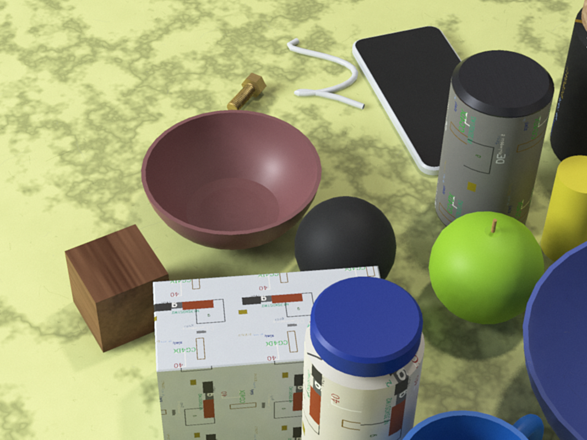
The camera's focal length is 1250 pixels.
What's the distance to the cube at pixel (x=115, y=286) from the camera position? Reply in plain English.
770 millimeters from the camera.
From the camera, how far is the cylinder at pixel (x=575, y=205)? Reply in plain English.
Roughly 814 millimeters from the viewpoint.
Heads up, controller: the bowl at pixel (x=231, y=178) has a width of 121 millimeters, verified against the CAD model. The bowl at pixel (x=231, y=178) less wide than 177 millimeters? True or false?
True
